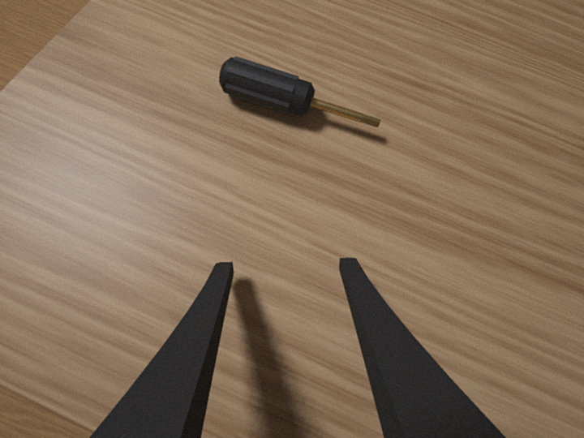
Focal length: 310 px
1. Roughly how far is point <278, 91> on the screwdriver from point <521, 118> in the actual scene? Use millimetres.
149 mm
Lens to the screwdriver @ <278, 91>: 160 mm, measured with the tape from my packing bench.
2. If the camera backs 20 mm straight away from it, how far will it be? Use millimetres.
180 mm
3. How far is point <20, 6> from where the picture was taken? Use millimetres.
1148 mm
